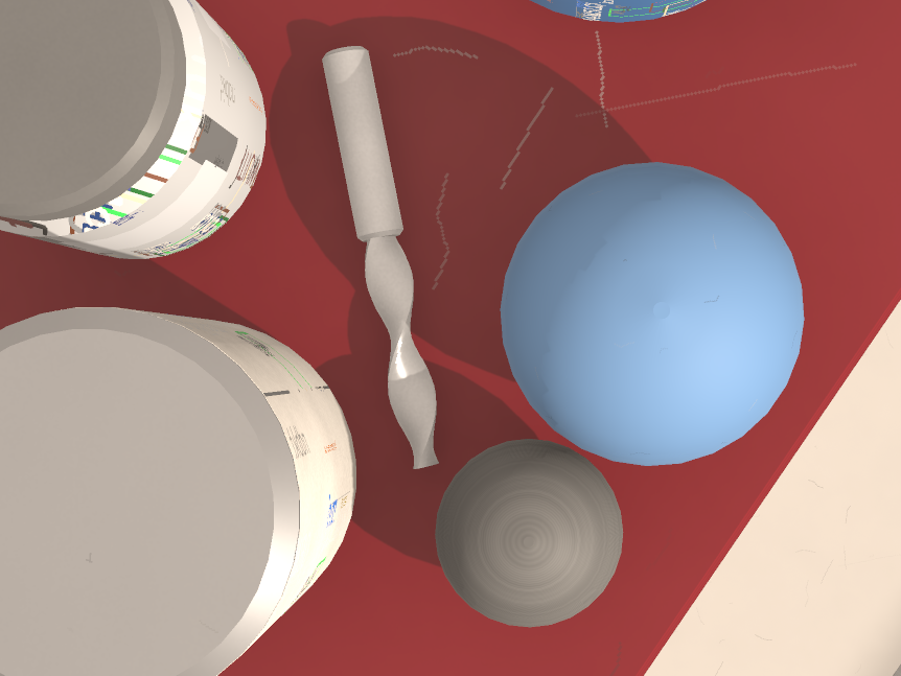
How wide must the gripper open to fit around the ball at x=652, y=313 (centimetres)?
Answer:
about 6.4cm
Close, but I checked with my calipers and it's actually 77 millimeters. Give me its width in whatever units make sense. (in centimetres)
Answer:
7.7cm
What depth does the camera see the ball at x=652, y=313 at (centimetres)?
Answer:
about 43.4cm
